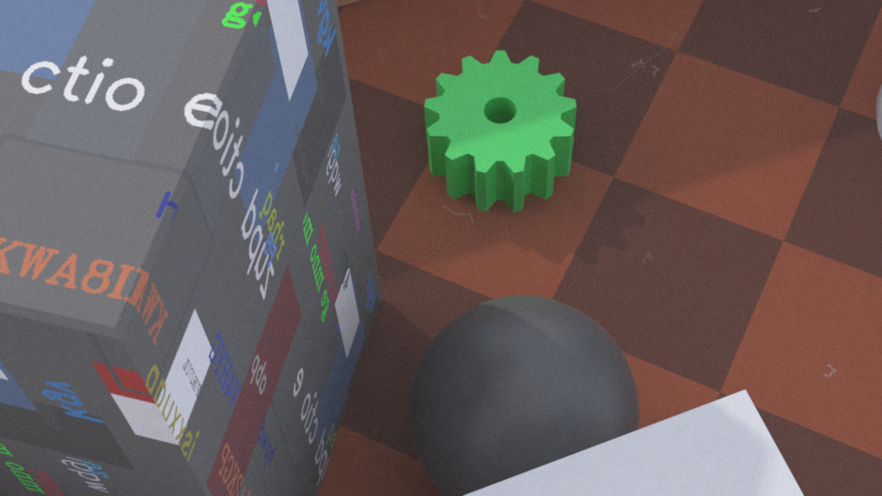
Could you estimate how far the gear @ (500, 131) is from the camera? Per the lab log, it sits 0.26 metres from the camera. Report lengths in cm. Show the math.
Distance from the camera ≈ 26.0 cm (given)
Answer: 26.0 cm
